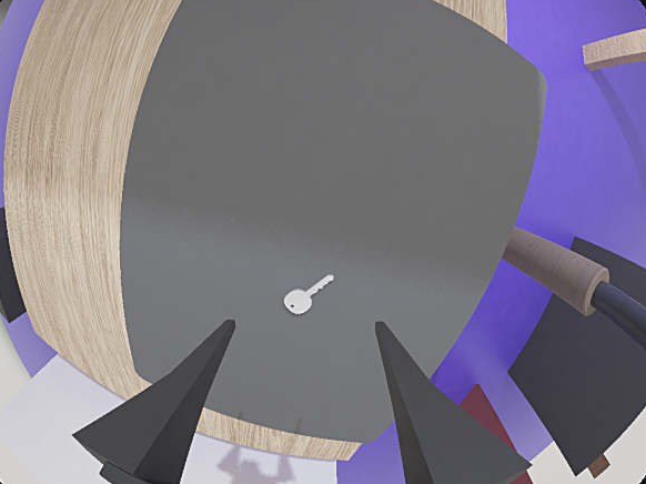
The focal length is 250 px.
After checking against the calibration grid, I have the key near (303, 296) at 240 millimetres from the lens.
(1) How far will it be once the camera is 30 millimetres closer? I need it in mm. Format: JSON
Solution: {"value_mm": 210}
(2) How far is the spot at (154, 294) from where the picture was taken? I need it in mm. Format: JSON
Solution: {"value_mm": 248}
